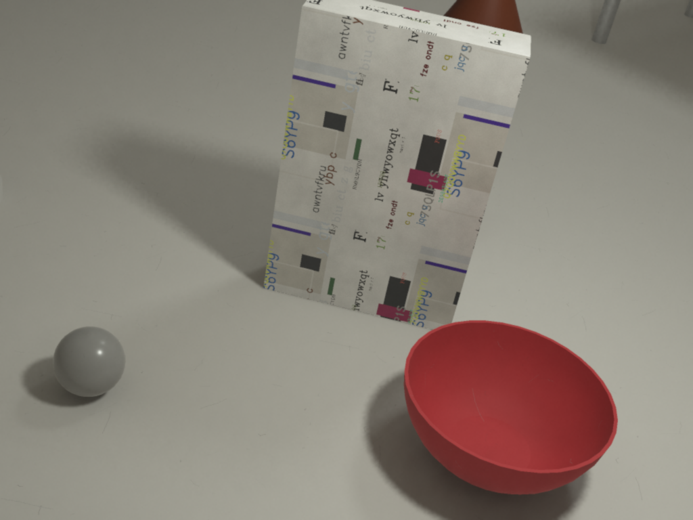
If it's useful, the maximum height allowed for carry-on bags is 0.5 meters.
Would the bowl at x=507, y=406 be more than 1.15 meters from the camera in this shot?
No.
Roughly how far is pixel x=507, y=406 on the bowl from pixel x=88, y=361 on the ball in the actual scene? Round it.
Roughly 0.36 meters.
